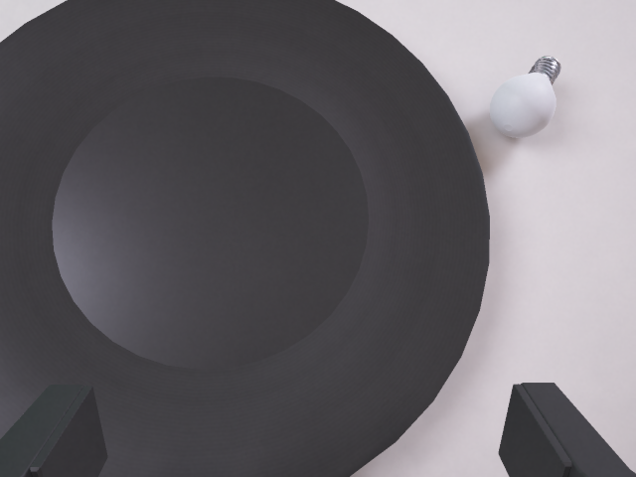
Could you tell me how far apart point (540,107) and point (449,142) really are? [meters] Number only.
0.046

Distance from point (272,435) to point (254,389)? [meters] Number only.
0.02

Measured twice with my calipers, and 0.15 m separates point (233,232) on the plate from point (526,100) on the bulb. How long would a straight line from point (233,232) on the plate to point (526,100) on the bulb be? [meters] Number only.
0.15

